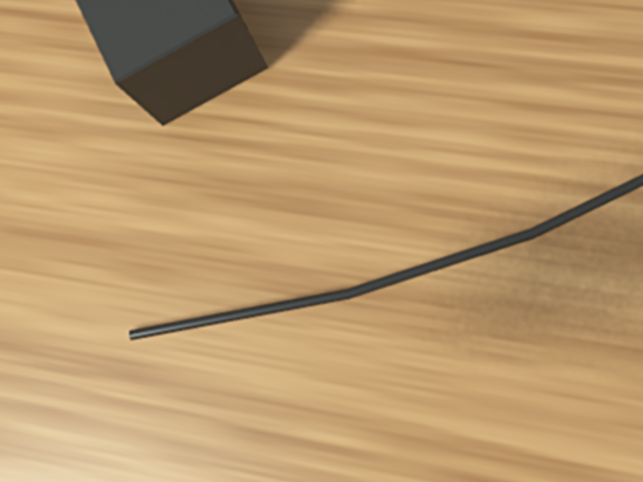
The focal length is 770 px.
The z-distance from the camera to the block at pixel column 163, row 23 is 236mm.
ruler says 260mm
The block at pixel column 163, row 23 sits 260mm from the camera.
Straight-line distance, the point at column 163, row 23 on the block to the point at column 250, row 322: 110mm.
